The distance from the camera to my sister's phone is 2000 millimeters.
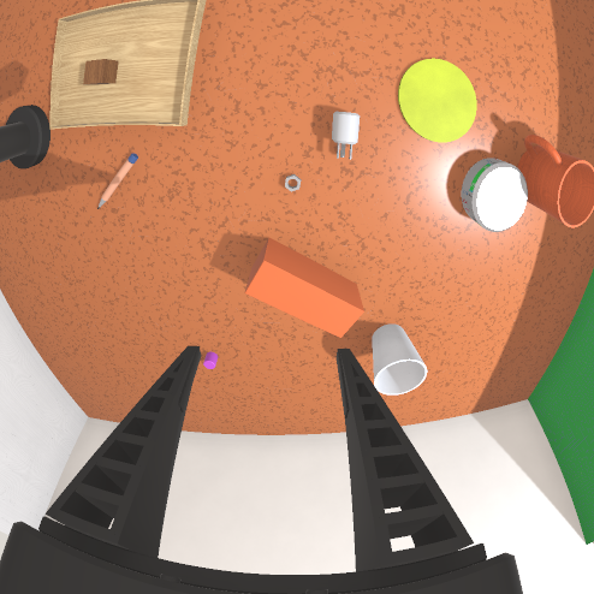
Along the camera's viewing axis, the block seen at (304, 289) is 316 millimeters out.
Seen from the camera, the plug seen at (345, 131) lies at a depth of 249 millimeters.
